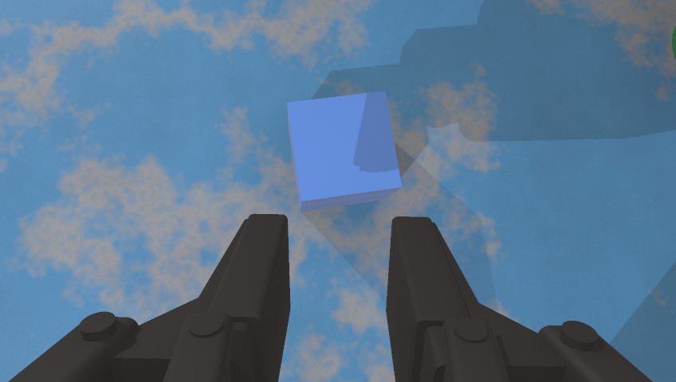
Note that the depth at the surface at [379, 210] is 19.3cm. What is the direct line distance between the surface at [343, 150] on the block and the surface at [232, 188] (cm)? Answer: 5.5cm.
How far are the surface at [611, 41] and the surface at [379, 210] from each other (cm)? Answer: 13.6cm.
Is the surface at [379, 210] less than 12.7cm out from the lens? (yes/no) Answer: No.
